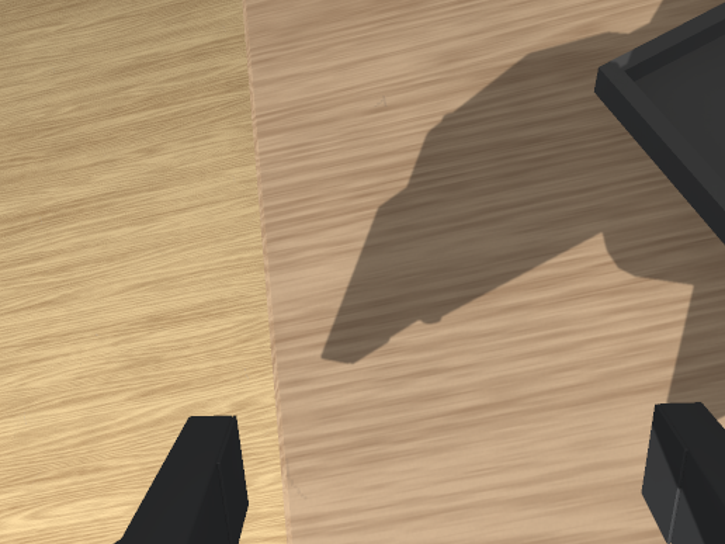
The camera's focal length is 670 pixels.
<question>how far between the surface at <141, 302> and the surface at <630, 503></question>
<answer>979 mm.</answer>
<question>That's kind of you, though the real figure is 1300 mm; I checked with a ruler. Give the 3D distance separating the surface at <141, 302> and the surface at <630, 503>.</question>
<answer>1300 mm.</answer>
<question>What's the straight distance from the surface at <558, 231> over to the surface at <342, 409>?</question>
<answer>101 mm.</answer>
